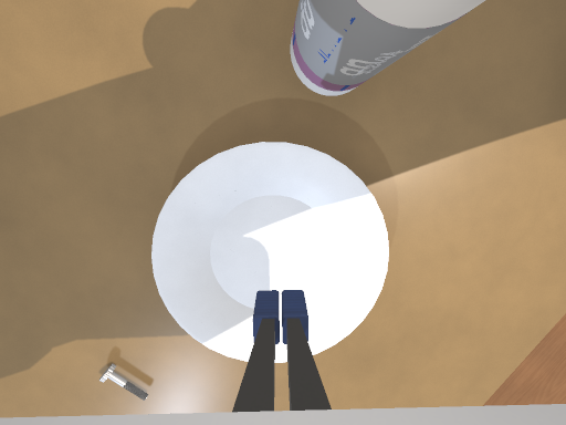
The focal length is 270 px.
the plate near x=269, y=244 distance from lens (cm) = 18
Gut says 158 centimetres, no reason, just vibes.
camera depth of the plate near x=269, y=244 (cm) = 18
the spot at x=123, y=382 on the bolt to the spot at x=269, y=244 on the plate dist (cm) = 15
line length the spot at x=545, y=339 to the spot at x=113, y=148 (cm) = 66
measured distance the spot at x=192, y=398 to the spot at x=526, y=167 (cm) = 30
